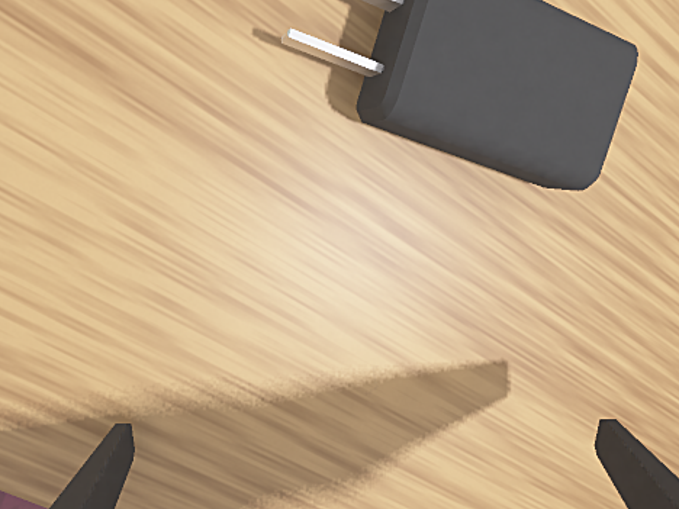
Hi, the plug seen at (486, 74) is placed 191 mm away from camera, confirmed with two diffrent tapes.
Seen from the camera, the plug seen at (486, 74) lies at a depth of 191 mm.
